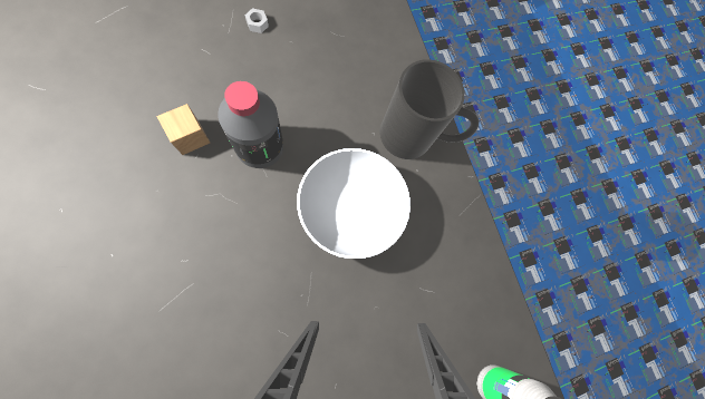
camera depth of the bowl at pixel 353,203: 46.1 cm
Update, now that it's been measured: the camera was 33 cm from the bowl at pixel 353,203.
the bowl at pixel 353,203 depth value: 33 cm
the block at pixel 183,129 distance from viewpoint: 30.4 cm
